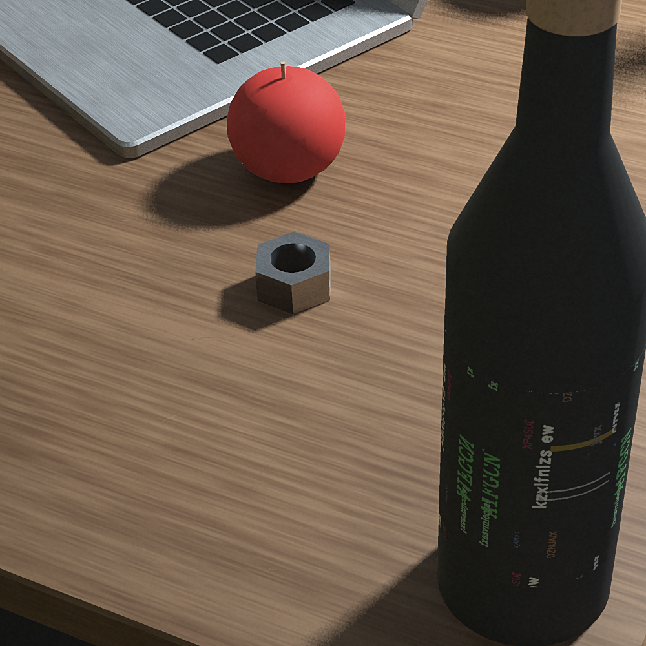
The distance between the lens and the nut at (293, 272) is 82cm.
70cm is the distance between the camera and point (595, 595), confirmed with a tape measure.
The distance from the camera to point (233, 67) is 104.4cm.
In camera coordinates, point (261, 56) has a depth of 105.3cm.
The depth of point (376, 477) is 78.5cm.
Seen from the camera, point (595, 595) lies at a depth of 70cm.
